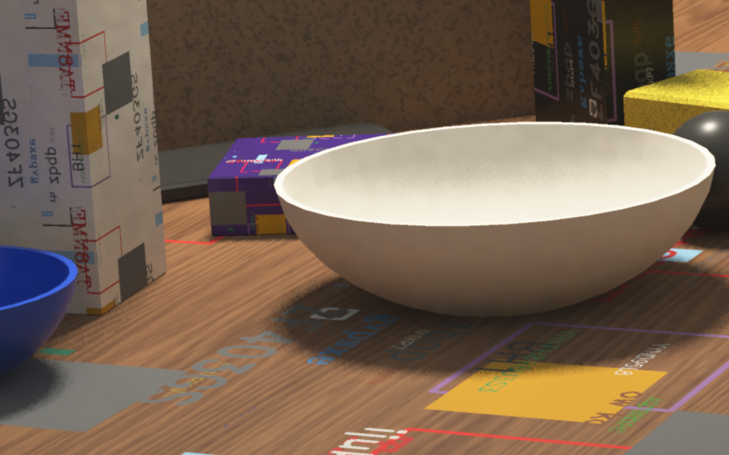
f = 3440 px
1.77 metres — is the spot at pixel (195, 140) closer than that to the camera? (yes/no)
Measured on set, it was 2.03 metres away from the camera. No
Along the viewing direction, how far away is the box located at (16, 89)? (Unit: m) Roughly 1.68 metres
